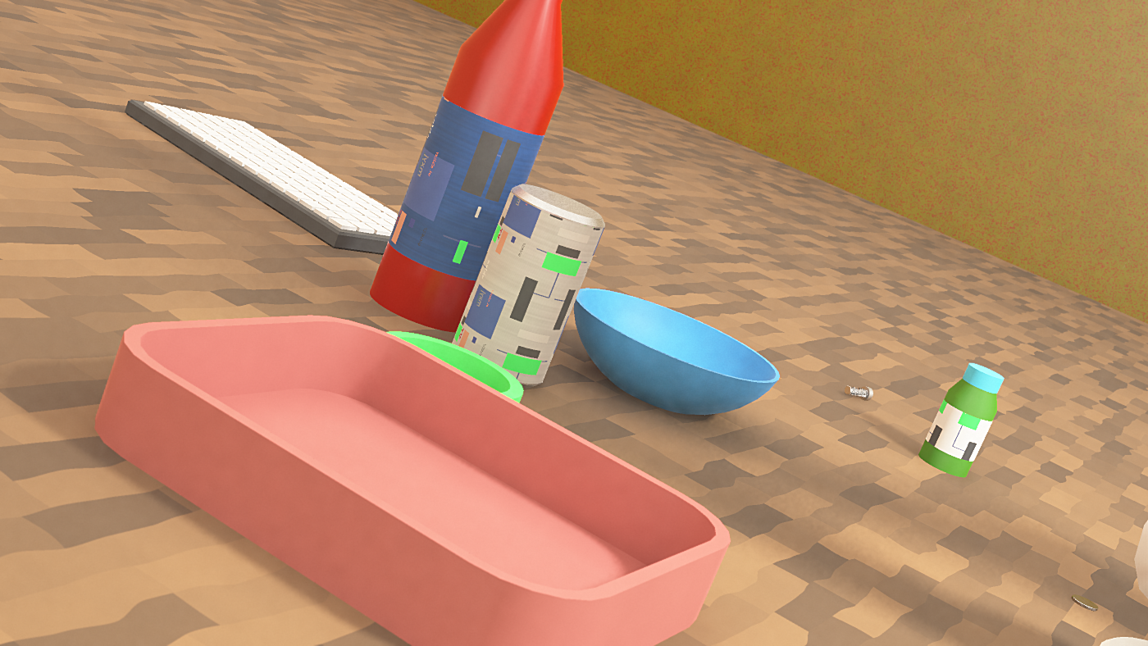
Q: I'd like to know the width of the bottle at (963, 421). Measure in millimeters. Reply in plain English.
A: It's about 42 mm across.
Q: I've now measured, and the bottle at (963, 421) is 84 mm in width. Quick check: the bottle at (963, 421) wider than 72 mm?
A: Yep.
